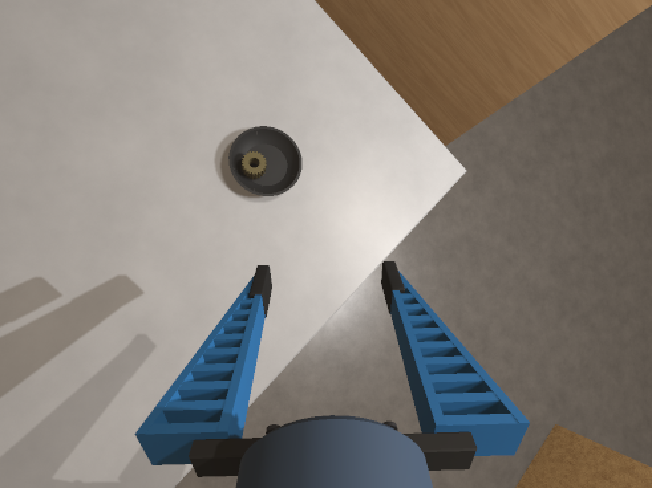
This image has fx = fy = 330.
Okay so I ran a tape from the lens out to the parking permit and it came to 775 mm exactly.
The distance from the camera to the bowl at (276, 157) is 374 mm.
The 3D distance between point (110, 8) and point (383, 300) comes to 1006 mm.
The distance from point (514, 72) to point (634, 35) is 1634 mm.
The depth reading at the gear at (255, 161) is 357 mm.
